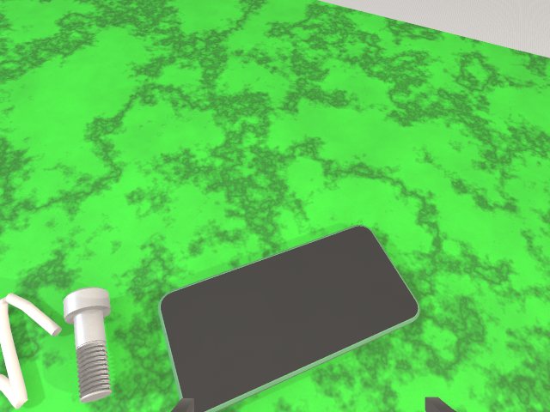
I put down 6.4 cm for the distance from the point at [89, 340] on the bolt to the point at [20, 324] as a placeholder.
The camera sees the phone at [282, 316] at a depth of 22.7 cm.
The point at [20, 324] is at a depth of 22.4 cm.
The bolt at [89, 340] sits 20.2 cm from the camera.
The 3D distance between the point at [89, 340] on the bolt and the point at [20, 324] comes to 5.8 cm.
